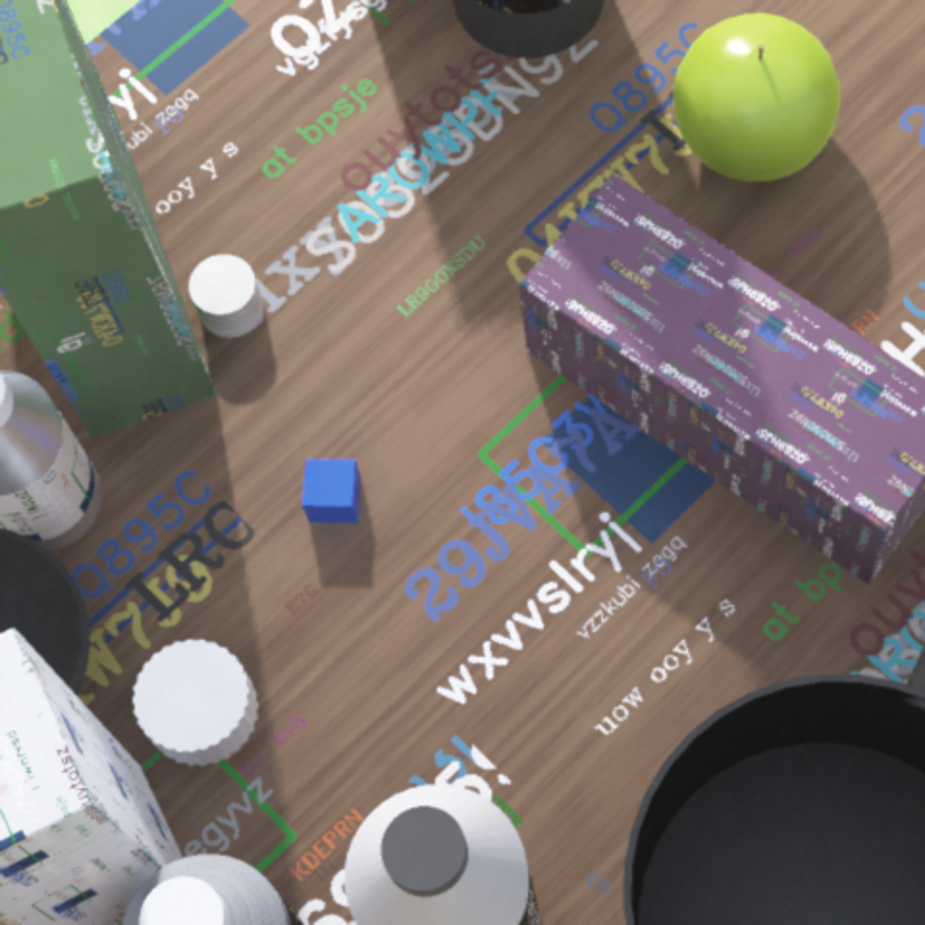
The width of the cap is 1.9 inches.
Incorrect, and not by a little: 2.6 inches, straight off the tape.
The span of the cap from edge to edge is 2.6 inches.
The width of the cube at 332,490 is 1.3 inches.
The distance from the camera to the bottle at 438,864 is 41.3 inches.
